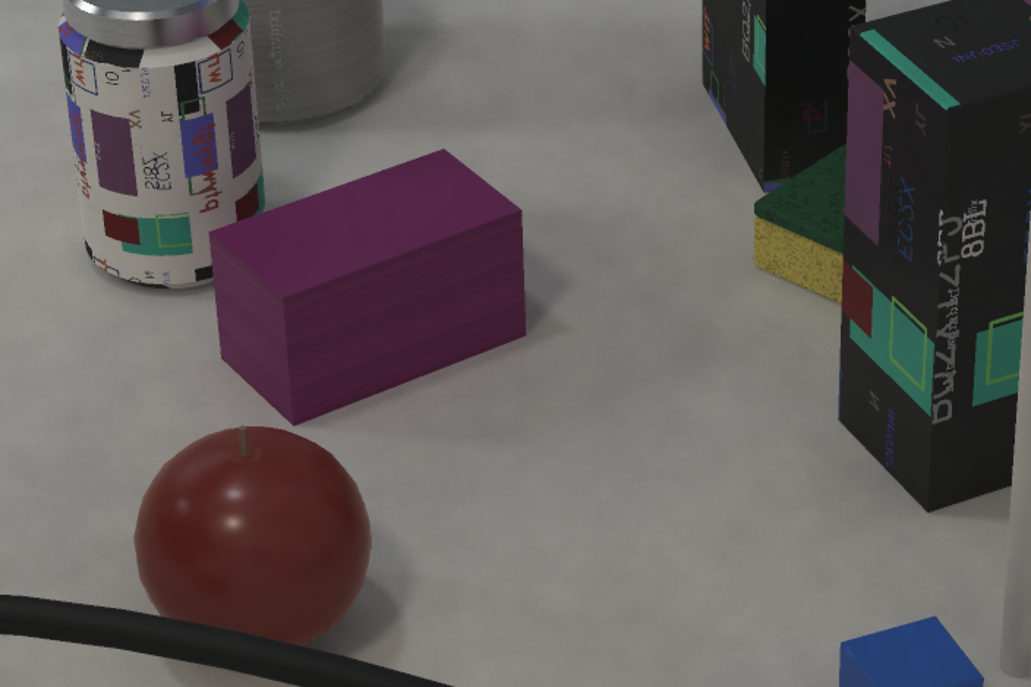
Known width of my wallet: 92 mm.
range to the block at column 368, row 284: 1207 mm.
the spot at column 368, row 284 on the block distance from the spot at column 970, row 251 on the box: 224 mm.
